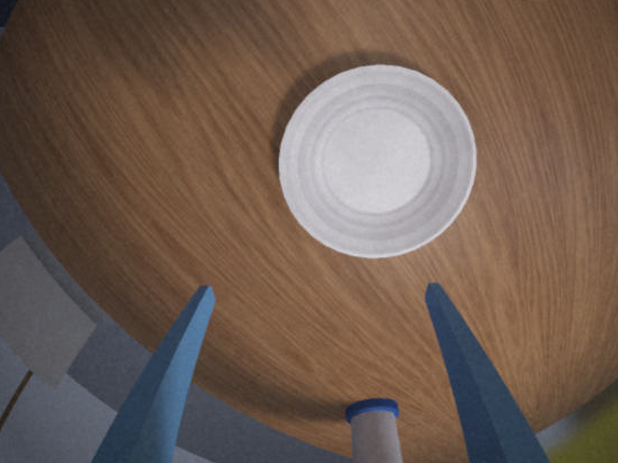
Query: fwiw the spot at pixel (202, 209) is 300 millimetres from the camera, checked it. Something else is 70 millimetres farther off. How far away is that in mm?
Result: 370 millimetres
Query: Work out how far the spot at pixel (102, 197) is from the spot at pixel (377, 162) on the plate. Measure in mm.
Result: 346 millimetres
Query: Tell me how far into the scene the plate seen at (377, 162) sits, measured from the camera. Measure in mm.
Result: 258 millimetres
